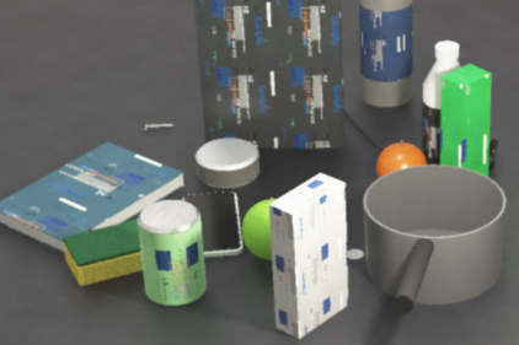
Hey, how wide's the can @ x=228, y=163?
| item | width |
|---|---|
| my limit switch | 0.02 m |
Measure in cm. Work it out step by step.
Distance from the camera ≈ 211.7 cm
Edges: (197, 166), (258, 160)
Apparent span = sqrt((258 - 197)^2 + (166 - 160)^2) = 61 px
Focal length ≈ 1590 px
Actual span = distance from the camera * apparent span / focal length = 211.7 * 61 / 1590 = 8.1 cm
